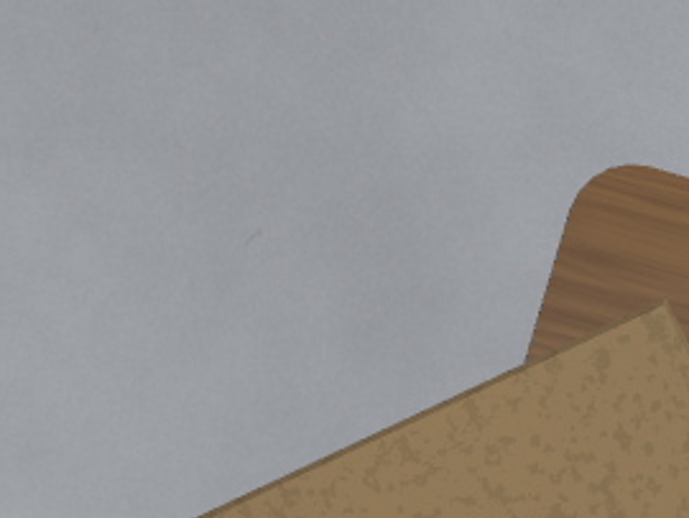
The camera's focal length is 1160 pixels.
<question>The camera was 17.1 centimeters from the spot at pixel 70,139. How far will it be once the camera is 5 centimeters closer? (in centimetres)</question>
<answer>12.1</answer>
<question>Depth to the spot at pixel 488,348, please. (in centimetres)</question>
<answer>16.2</answer>
